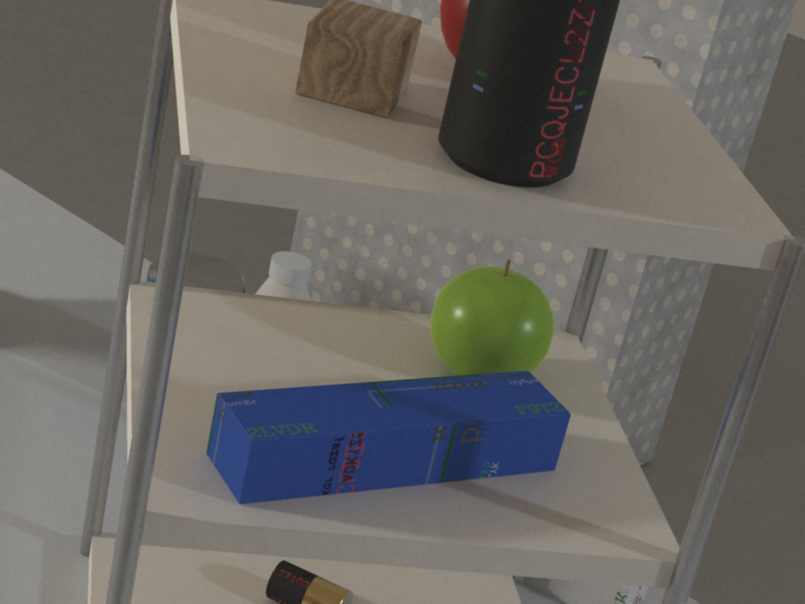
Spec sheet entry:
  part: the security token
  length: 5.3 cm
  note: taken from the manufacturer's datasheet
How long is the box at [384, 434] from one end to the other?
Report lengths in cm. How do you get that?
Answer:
Distance from the camera ≈ 90.0 cm
Edges: (206, 450), (568, 424)
Apparent size = √((568 − 206)² + (450 − 424)²) = 363 px
Focal length ≈ 1700 px
Real size = distance from the camera × apparent size / focal length = 90.0 × 363 / 1700 = 19.2 cm
